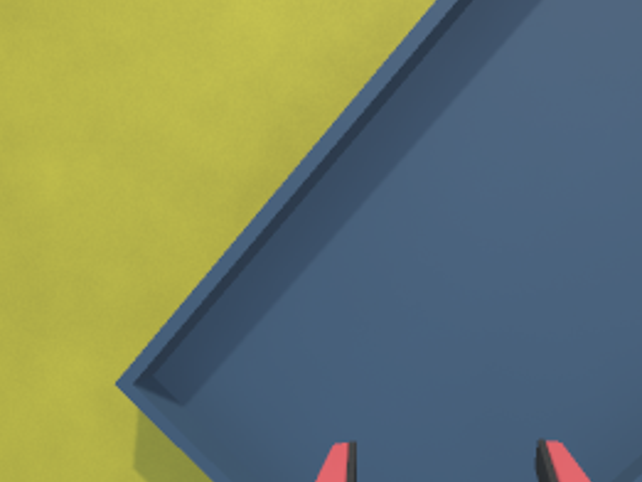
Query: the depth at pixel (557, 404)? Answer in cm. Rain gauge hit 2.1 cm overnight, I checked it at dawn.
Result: 16.4
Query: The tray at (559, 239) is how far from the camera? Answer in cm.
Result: 16.3
